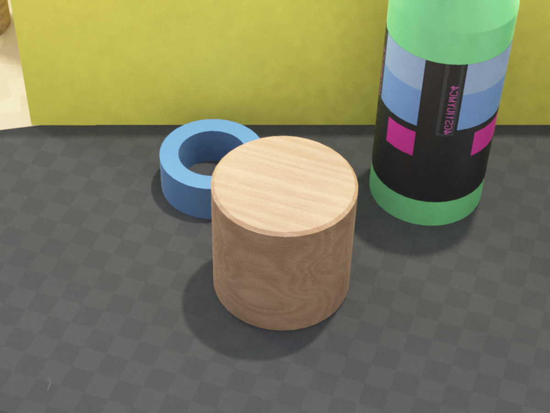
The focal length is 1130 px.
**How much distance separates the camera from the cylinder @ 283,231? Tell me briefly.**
The depth of the cylinder @ 283,231 is 43.5 centimetres.

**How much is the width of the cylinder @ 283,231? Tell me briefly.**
For the cylinder @ 283,231, the width is 5.8 centimetres.

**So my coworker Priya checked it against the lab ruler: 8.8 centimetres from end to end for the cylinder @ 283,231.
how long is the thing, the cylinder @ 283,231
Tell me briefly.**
The longest visible dimension of the cylinder @ 283,231 is 8.8 centimetres.

